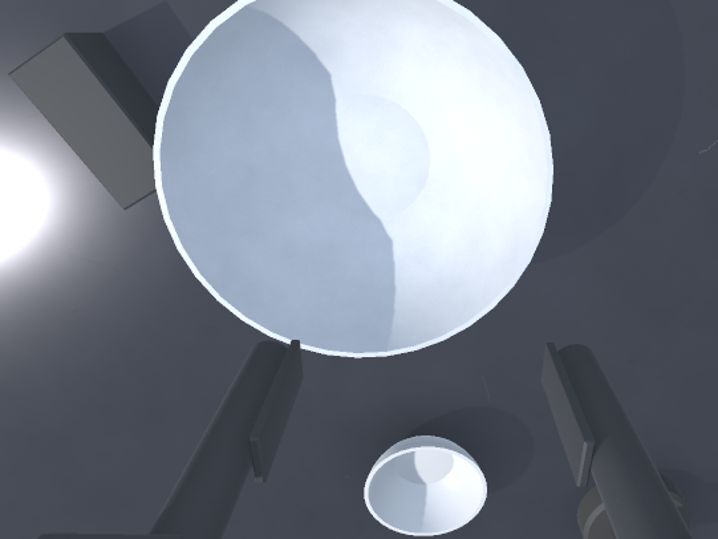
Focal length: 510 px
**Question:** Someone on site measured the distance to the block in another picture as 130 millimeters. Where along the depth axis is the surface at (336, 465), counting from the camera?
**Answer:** around 417 millimeters

